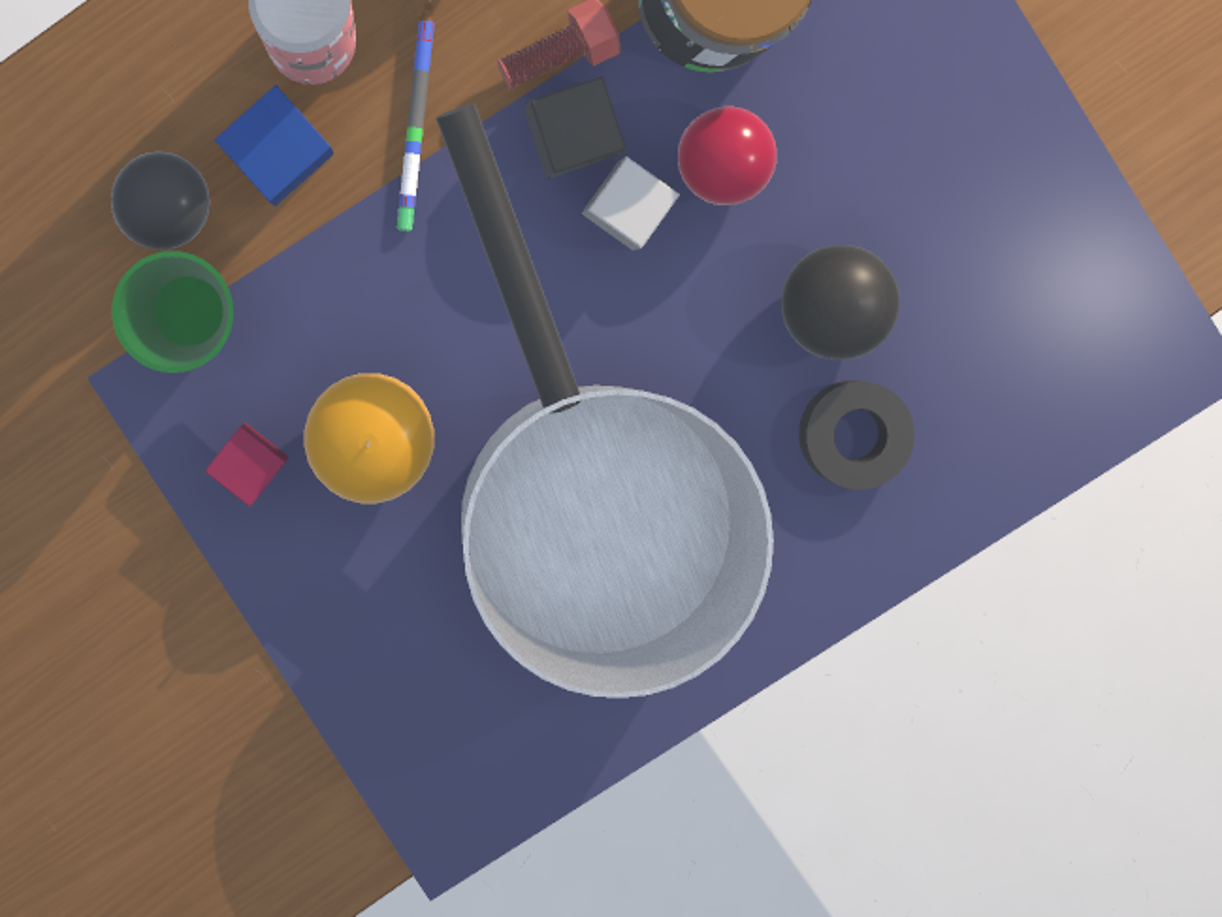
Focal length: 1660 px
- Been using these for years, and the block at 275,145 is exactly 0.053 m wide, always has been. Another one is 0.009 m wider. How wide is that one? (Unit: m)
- It works out to 0.062 m.
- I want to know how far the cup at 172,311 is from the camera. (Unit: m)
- Depth: 1.027 m.
